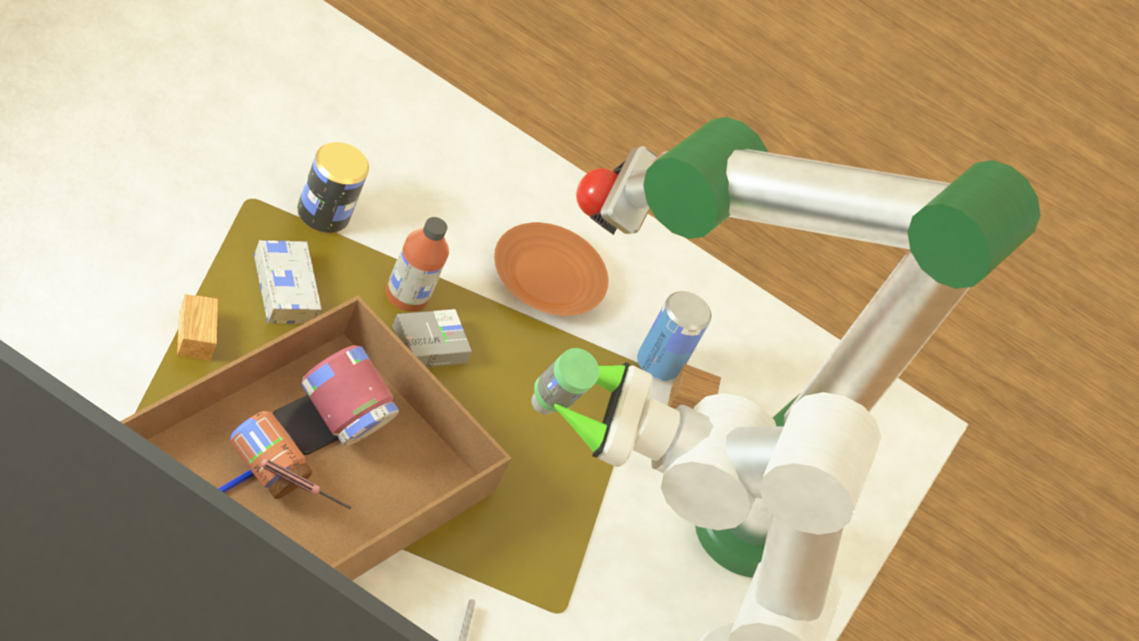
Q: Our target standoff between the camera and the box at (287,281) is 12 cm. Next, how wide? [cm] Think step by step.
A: Distance ≈ 334.3 cm
Edge pixels: (260, 286), (314, 275)
Size in the image = √((314 − 260)² + (286 − 275)²) = 55 px
Focal length ≈ 2570 px
Physical size = distance × size in the image / focal length = 334.3 × 55 / 2570 = 7.2 cm
